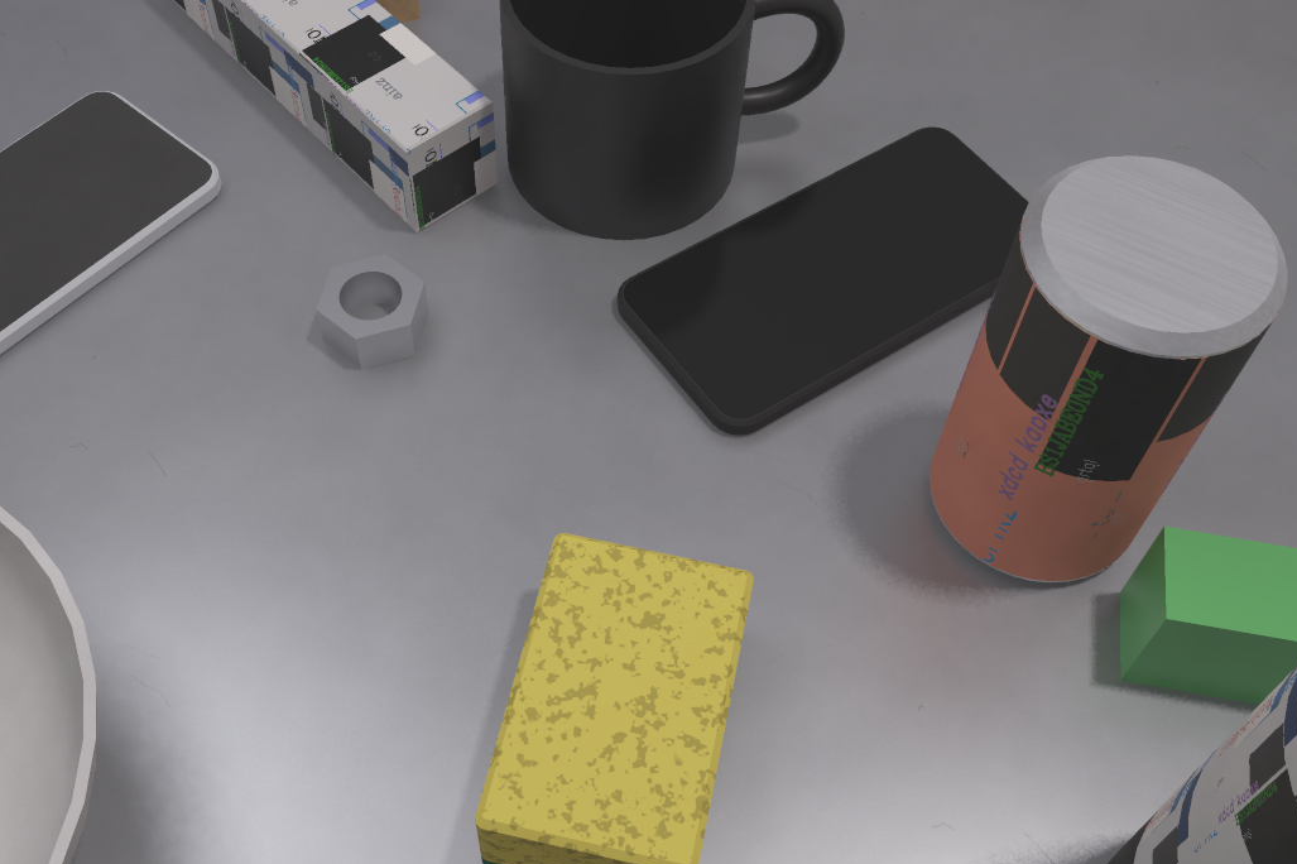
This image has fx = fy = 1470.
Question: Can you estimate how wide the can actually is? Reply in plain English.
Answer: The can: about 64mm.

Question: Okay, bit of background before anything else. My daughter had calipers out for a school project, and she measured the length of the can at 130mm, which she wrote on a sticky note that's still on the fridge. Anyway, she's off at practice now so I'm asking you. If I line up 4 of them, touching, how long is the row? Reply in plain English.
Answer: Going by the figure you gave, it's 520mm.

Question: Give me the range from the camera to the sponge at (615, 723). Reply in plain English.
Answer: The camera is 383mm from the sponge at (615, 723).

